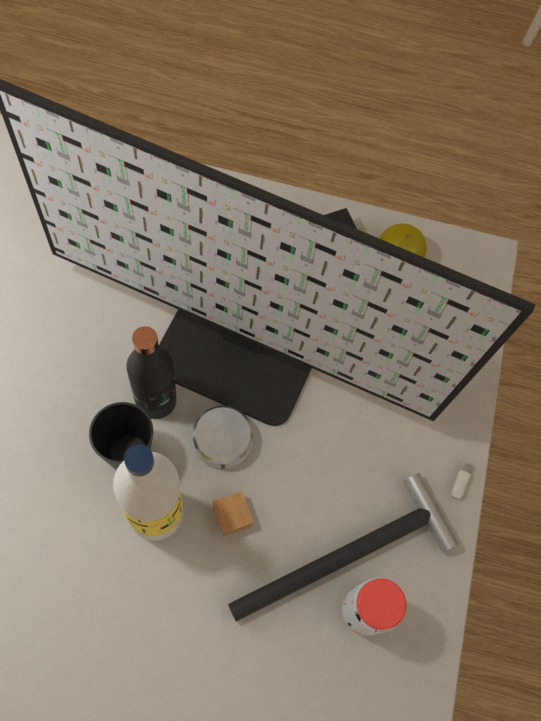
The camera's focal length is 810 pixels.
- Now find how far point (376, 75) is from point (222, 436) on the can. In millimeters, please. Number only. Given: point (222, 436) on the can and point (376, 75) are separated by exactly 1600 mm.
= 1600
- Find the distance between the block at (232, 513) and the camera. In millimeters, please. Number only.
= 1113
